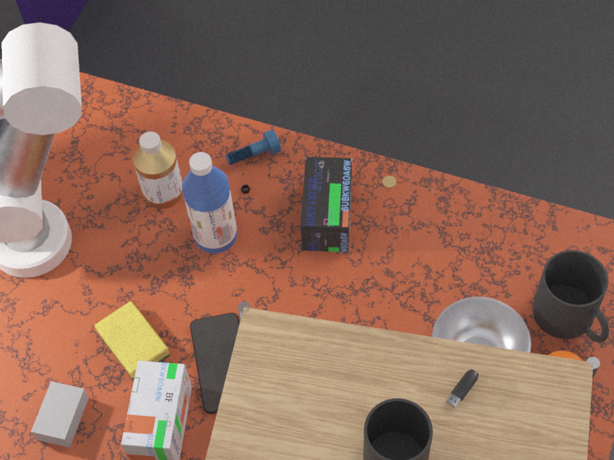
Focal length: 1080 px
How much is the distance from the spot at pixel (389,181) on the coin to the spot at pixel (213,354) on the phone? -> 389 mm
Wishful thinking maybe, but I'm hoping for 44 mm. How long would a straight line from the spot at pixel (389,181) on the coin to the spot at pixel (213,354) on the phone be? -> 389 mm
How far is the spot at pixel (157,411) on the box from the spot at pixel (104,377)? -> 146 mm
